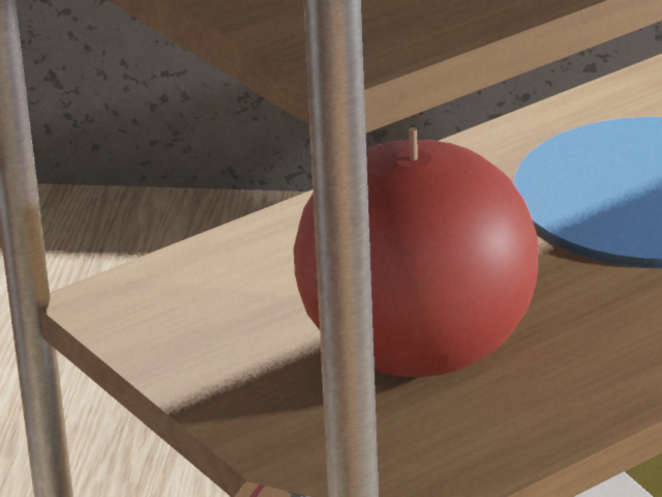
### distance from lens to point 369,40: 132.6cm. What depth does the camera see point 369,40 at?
132.6cm

